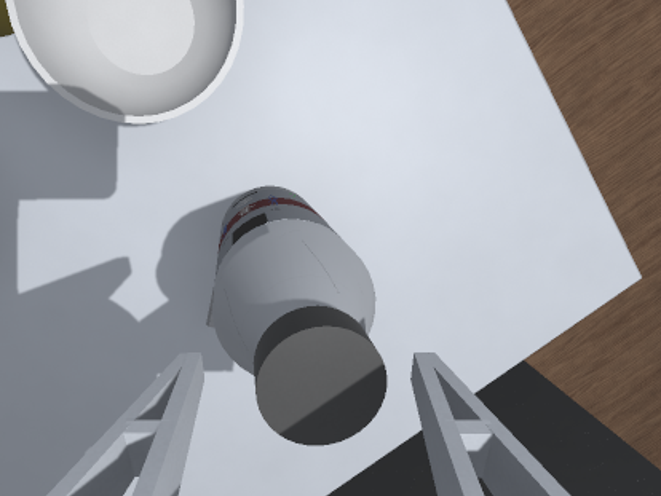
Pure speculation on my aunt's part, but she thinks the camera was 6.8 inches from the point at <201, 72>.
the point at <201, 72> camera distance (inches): 9.1
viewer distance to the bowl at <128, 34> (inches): 9.1
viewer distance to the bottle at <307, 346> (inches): 4.3
